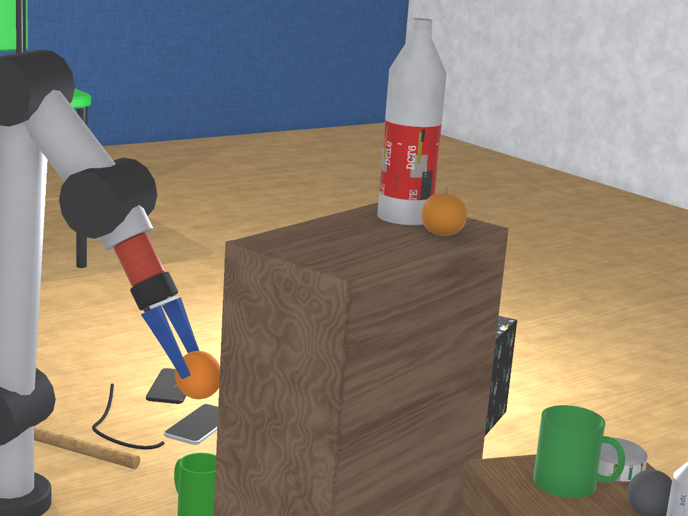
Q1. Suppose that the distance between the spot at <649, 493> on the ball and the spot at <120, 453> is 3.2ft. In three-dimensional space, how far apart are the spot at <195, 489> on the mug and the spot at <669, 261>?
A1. 6.9ft

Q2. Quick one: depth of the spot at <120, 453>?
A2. The camera is 7.2ft from the spot at <120, 453>.

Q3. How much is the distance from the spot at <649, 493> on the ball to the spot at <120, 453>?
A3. Based on your figure, 3.2ft.

